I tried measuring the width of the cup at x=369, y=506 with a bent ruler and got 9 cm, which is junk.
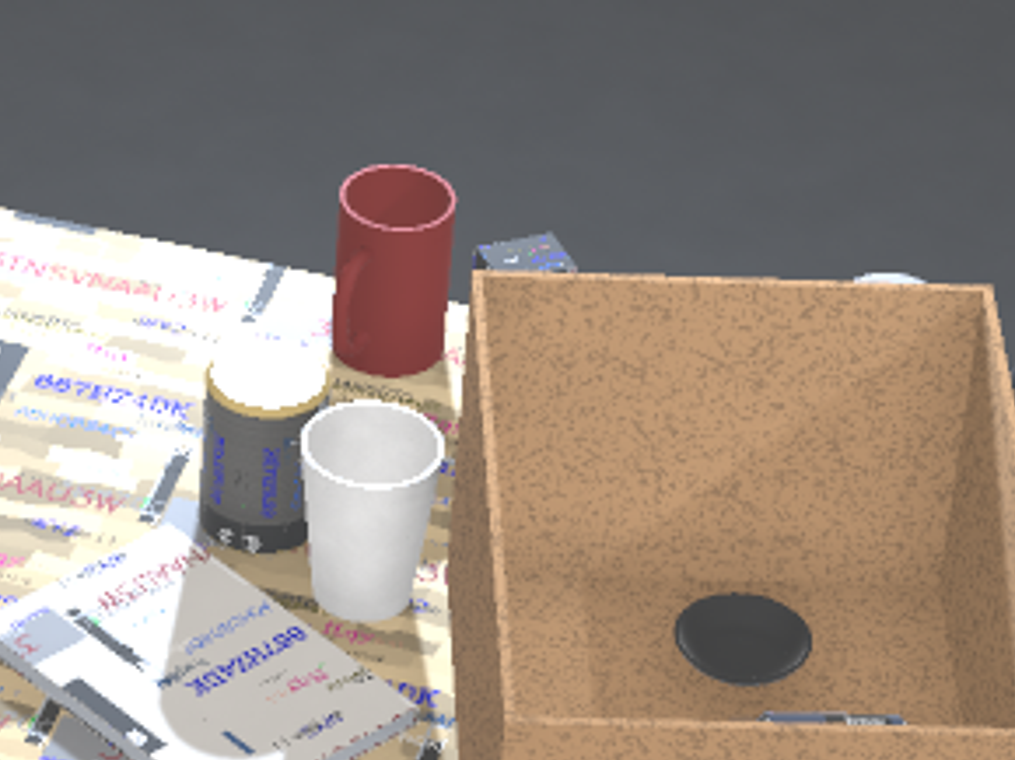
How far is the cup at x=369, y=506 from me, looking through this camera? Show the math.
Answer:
Physical size ≈ 7.1 cm
Edge pixels: (306, 511), (428, 511)
Apparent size = 428 − 306 = 122 px
Focal length ≈ 5540 px
Depth = focal length × physical size ÷ apparent size = 5540 × 7.1 ÷ 122 = 322.4 cm
